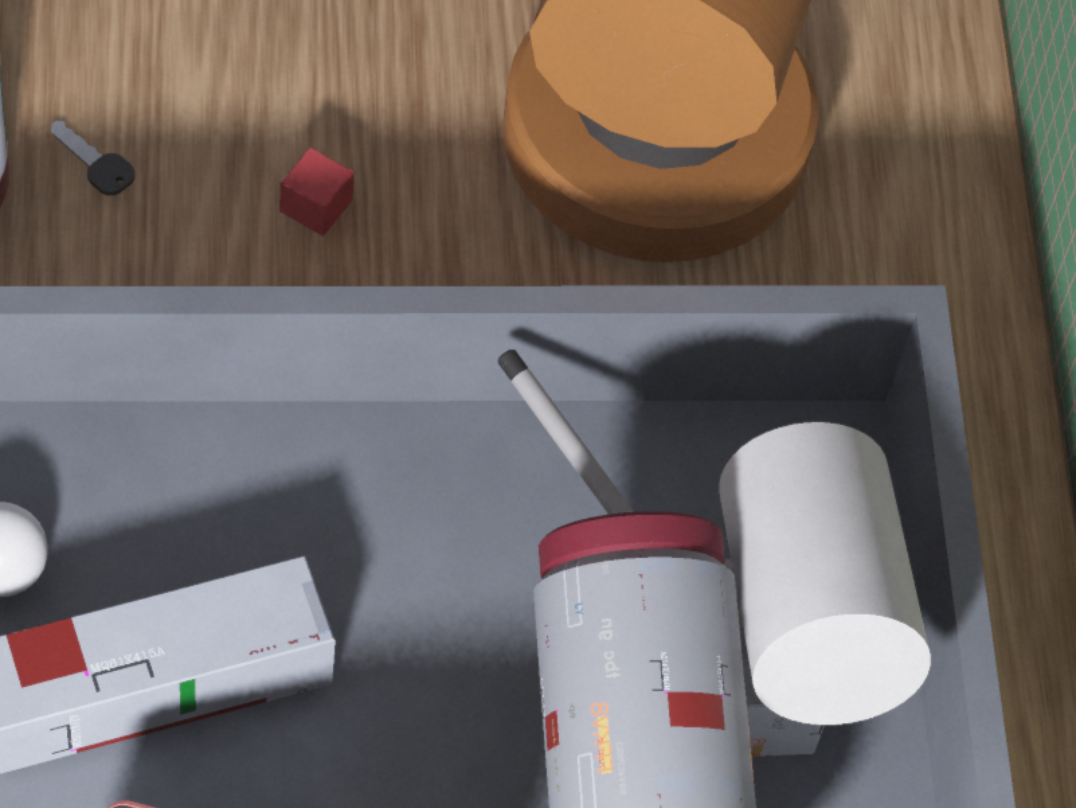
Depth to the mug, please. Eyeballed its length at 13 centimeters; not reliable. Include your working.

True span ≈ 11.9 cm
Edge pixels: (788, 427), (853, 721)
Span in the image = √((853 − 788)² + (721 − 427)²) = 301 px
Focal length ≈ 3340 px
Distance from the camera = focal length × true span ÷ span in the image = 3340 × 11.9 ÷ 301 = 132.0 cm
